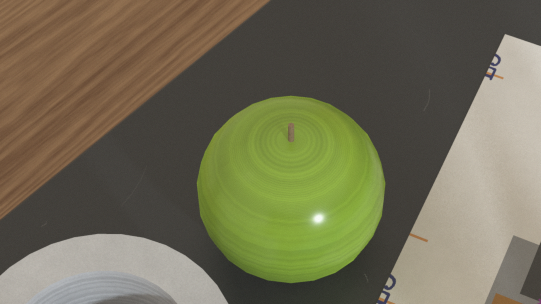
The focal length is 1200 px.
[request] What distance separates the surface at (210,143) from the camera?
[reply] 51cm
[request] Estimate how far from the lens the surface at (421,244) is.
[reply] 55cm
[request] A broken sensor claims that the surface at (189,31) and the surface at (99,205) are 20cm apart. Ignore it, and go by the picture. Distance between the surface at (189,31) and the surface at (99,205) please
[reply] 127cm
